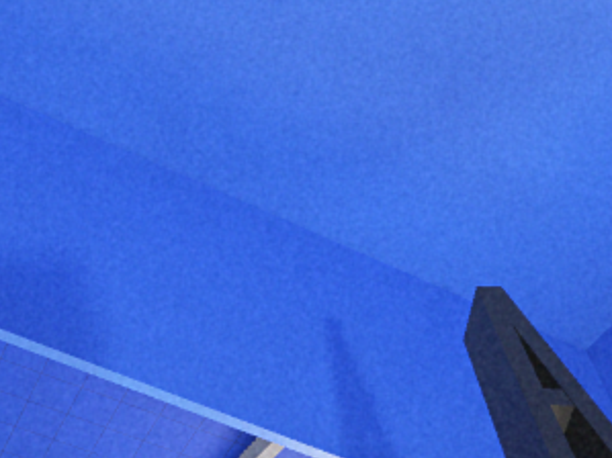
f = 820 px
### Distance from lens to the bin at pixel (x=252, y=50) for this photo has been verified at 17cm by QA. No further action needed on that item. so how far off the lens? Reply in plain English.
Based on your figure, 17cm.

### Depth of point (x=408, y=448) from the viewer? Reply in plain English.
Depth: 15.4cm.

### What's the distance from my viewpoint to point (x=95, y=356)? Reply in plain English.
12.9cm.

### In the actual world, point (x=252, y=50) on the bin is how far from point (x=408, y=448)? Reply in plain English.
Straight line: 8.4cm.

